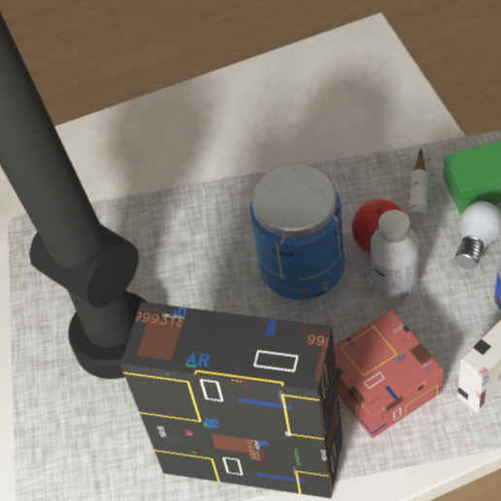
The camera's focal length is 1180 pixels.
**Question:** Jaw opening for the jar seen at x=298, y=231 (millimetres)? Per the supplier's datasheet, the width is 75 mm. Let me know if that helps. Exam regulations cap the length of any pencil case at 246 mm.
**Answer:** 75 mm.

